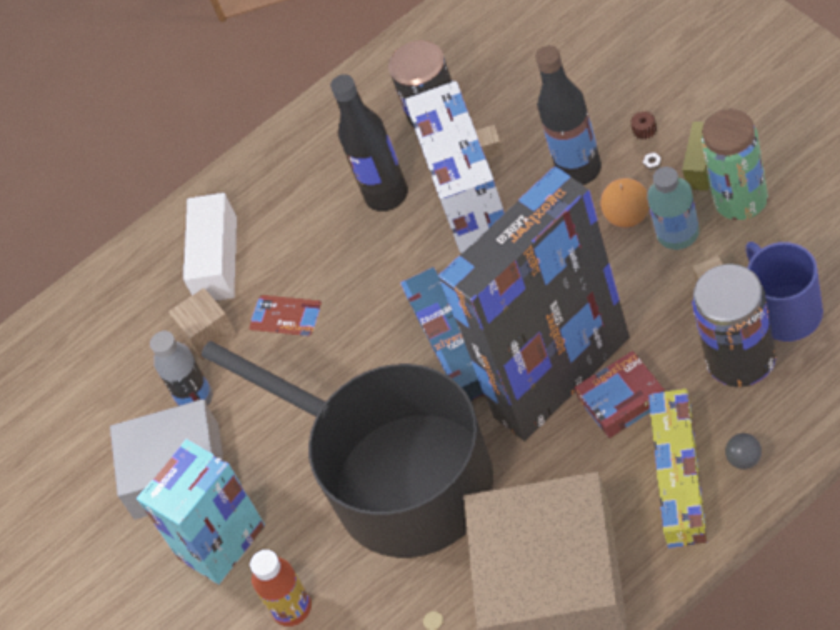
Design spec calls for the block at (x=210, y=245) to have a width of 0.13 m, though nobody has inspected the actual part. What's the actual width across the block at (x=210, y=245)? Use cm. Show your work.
Depth ≈ 289.0 cm
Opposite edges: (185, 245), (233, 247)
Span in the image = √((233 − 185)² + (247 − 245)²) = 48 px
Focal length ≈ 2240 px
Physical span = depth × span in the image ÷ focal length = 289.0 × 48 ÷ 2240 = 6.2 cm
